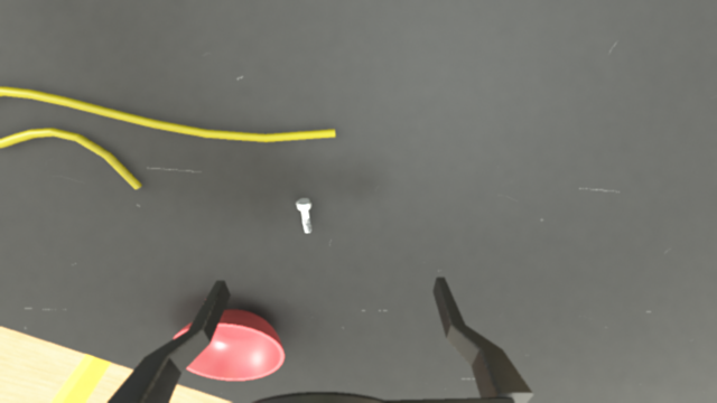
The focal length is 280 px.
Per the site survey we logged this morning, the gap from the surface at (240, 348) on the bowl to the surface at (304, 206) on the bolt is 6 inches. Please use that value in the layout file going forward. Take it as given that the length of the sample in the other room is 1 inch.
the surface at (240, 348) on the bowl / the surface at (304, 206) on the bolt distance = 6 inches
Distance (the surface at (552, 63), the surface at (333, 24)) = 4 inches
